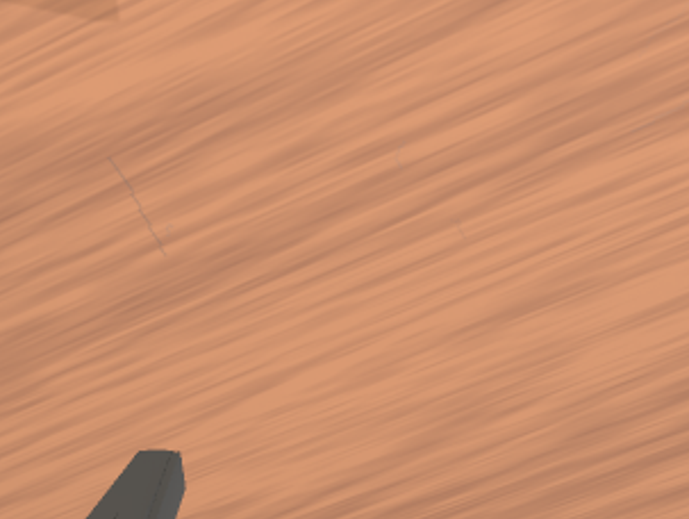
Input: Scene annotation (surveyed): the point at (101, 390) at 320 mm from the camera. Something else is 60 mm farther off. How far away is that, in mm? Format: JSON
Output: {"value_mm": 380}
